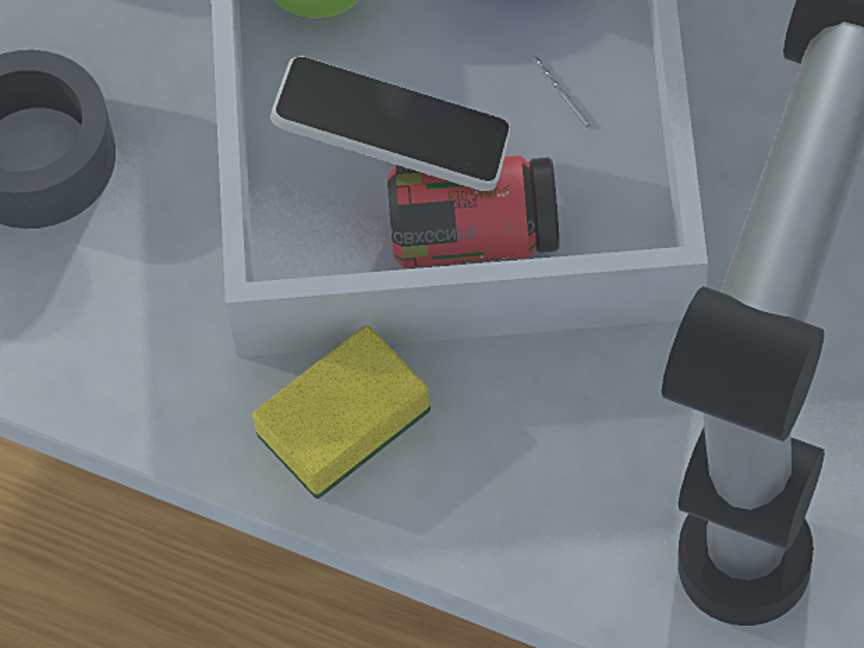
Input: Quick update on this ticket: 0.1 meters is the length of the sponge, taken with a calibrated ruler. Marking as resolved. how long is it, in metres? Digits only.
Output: 0.1
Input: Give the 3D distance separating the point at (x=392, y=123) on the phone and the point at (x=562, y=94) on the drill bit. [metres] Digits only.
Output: 0.15
